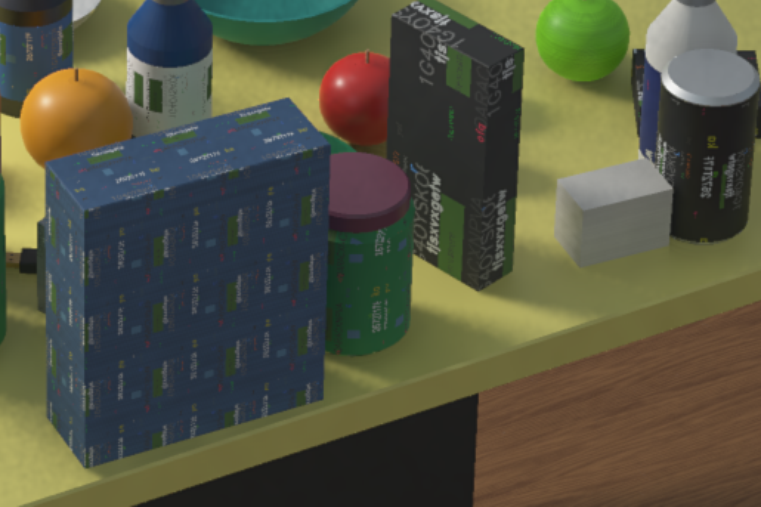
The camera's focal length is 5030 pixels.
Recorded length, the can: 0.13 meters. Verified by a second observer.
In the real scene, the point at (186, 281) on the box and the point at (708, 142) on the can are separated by 0.4 meters, point to point.
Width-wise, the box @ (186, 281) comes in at 0.18 meters.
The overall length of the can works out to 0.13 meters.
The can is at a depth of 3.27 meters.
